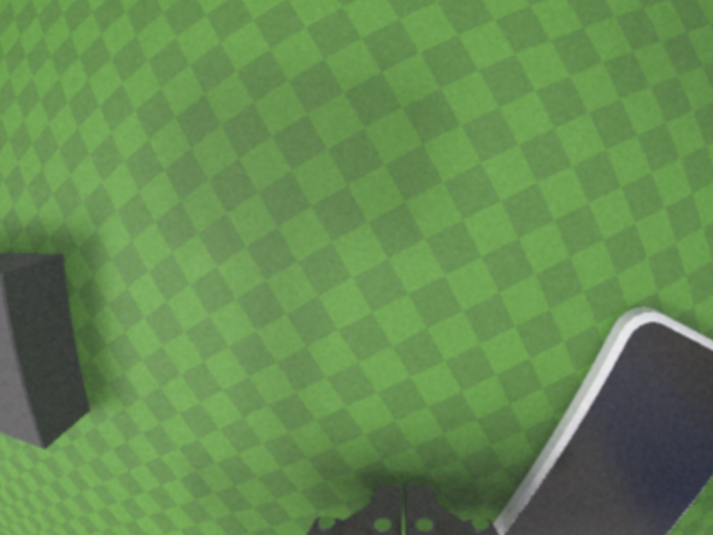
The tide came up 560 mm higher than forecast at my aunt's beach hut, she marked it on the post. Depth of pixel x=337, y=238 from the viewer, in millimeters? 112
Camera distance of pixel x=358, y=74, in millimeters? 103
